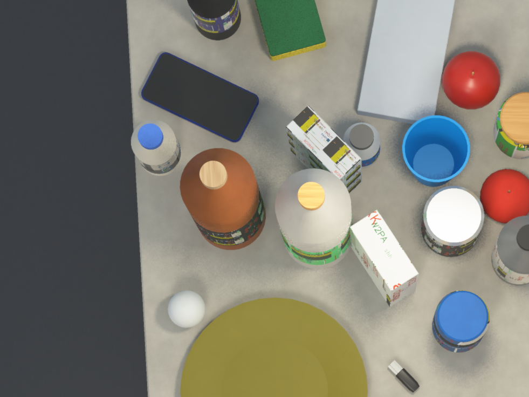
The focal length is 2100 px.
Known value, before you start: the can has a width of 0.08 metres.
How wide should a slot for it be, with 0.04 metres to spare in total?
0.12 metres.
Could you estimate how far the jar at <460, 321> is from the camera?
2.74 metres.
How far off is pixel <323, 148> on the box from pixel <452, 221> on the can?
0.2 metres.
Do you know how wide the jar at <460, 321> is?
0.07 metres.
